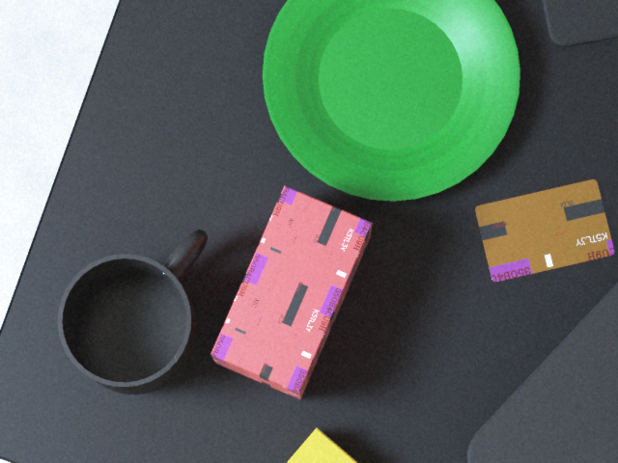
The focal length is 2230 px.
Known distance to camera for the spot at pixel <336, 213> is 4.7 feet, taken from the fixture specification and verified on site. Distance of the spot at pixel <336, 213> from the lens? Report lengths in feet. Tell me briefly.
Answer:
4.7 feet.
